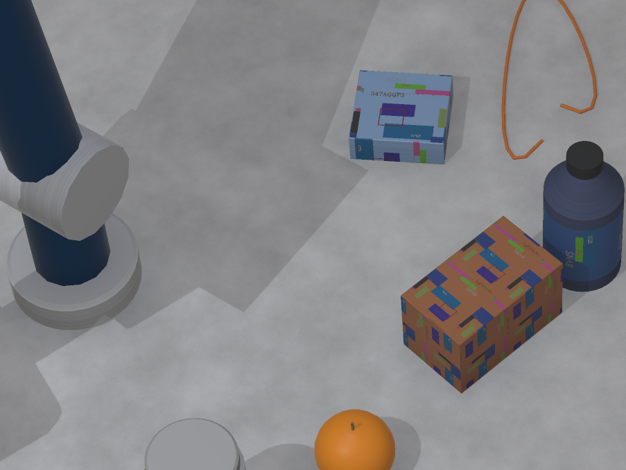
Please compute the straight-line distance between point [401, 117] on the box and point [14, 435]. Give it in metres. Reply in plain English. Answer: The straight-line distance between point [401, 117] on the box and point [14, 435] is 0.44 m.
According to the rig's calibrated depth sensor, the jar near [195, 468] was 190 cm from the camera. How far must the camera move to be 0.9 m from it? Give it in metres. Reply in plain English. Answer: It works out to 1 m.
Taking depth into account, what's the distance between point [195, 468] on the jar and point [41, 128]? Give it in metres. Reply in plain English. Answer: A straight line from point [195, 468] on the jar to point [41, 128] would be 0.29 m long.
